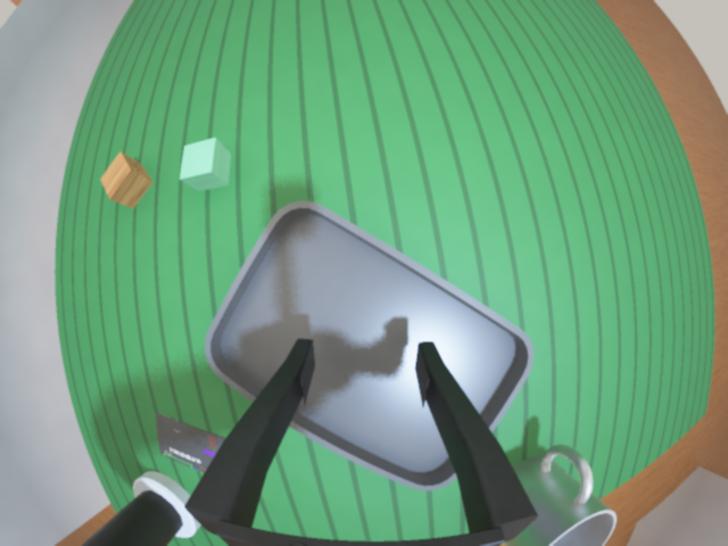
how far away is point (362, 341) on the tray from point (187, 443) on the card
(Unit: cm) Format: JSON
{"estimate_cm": 20.8}
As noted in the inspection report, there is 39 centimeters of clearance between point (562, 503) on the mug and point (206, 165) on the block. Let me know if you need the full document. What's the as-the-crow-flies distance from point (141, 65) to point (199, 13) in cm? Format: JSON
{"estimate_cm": 11.7}
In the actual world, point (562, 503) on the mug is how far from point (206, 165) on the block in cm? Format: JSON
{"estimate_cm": 39}
